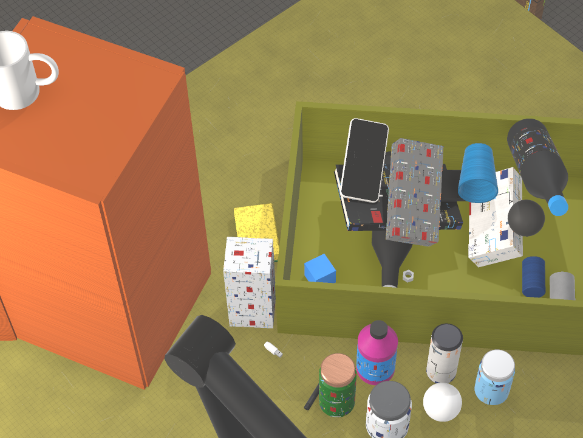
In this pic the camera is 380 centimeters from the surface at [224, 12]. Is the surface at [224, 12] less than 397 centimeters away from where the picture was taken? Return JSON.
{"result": true}
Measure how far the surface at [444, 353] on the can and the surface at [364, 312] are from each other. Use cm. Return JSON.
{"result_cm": 15}
